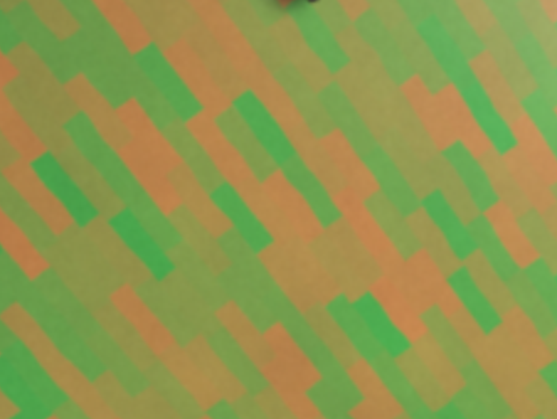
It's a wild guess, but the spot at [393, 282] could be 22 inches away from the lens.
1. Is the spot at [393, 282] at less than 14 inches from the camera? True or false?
False
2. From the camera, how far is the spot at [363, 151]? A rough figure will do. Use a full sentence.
The range from the camera to the spot at [363, 151] is 17 inches.
